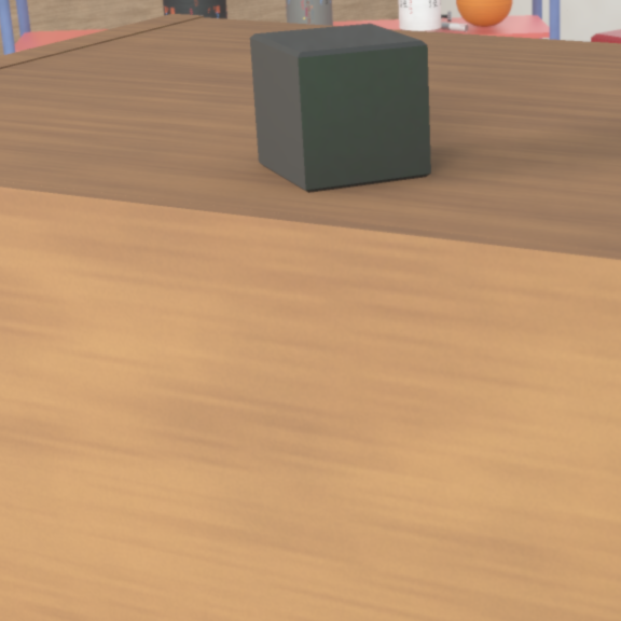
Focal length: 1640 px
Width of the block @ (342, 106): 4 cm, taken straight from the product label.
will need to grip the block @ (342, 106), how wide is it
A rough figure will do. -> 4 cm
